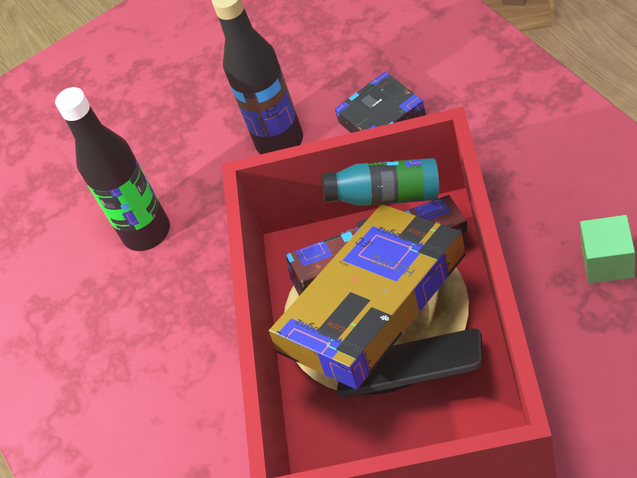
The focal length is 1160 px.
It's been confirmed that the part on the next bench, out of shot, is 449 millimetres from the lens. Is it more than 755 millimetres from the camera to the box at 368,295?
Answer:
yes
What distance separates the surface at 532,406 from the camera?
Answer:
The surface at 532,406 sits about 986 millimetres away.
